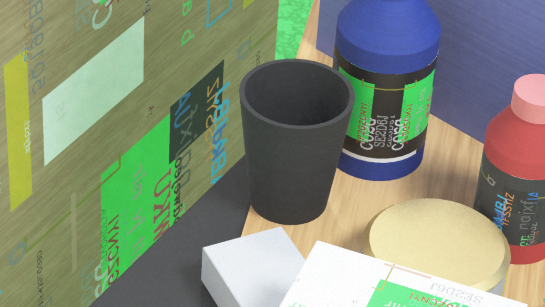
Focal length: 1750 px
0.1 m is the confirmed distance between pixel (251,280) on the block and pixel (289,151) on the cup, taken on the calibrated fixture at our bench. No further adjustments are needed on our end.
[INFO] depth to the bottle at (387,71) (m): 1.277
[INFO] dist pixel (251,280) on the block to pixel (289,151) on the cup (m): 0.1
